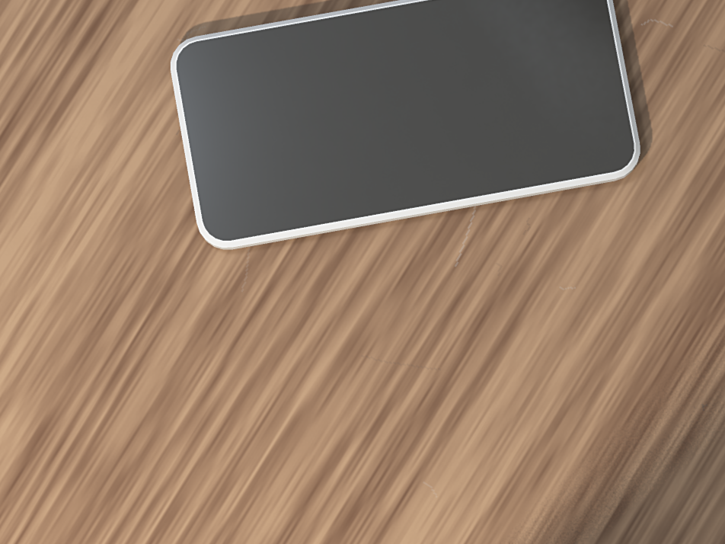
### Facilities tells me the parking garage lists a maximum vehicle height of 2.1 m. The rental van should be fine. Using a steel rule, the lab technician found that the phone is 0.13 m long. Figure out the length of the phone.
0.13 m

